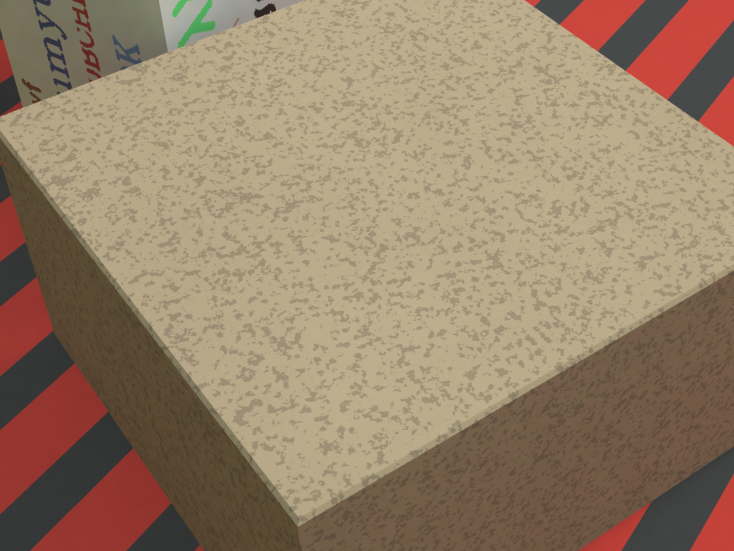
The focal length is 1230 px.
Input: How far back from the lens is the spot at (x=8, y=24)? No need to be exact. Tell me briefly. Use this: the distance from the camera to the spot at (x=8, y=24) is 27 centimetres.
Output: The stated value is 27 centimetres.
